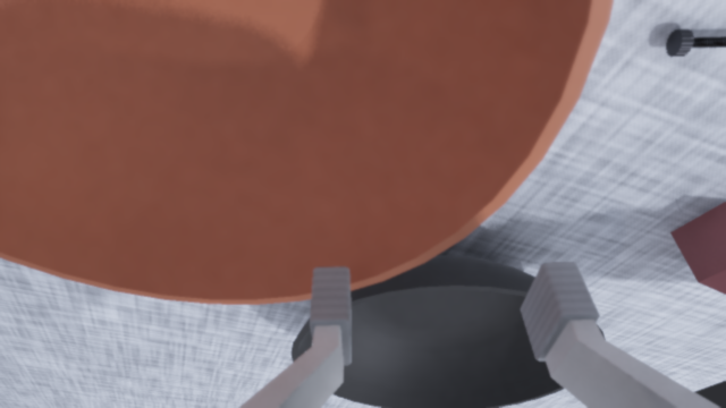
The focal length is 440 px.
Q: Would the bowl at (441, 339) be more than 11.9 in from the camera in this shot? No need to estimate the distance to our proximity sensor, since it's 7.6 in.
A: no
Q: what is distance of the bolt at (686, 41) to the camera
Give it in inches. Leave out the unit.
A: 4.6
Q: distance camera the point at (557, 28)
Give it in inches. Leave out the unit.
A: 2.8
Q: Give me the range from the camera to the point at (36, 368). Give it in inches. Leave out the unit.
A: 13
